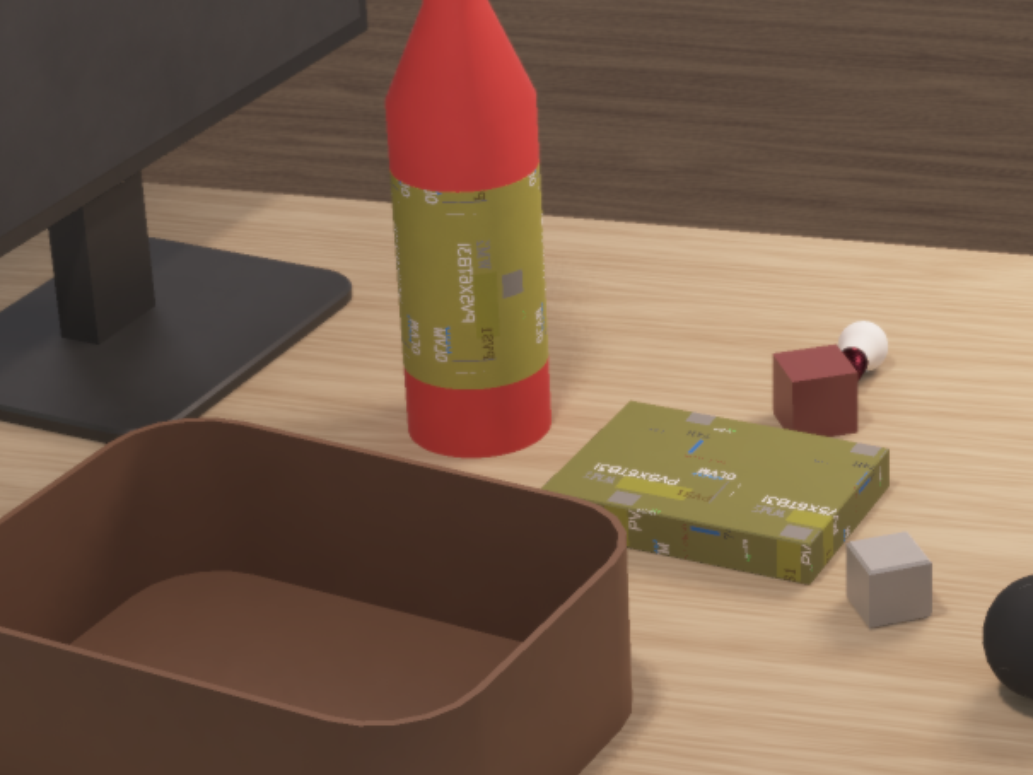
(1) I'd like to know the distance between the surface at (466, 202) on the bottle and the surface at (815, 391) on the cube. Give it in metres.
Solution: Approx. 0.21 m
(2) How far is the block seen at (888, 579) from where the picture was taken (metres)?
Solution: Approx. 1.41 m
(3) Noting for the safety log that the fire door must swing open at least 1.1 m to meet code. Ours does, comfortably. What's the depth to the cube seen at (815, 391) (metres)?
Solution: Approx. 1.58 m
